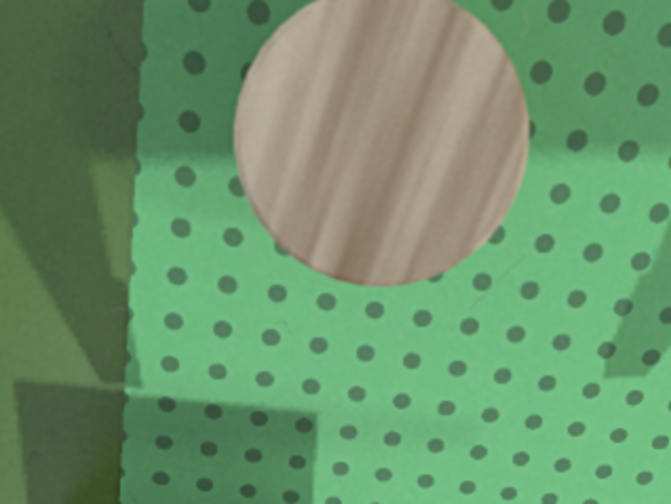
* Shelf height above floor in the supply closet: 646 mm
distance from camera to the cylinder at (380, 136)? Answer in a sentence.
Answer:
The range from the camera to the cylinder at (380, 136) is 93 mm.
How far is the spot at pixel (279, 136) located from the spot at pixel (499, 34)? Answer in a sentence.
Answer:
Measured point to point, the spot at pixel (279, 136) and the spot at pixel (499, 34) are 49 mm apart.
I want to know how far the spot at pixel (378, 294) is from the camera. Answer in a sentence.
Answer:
The distance from the camera to the spot at pixel (378, 294) is 134 mm.
